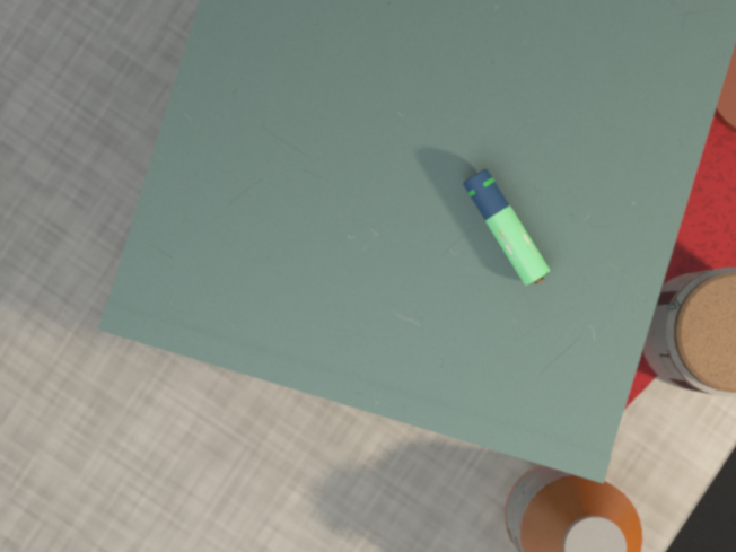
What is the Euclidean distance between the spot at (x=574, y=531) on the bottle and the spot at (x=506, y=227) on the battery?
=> 32.4 centimeters.
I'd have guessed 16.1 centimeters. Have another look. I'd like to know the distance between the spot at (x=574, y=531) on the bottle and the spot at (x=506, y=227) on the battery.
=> 32.4 centimeters.
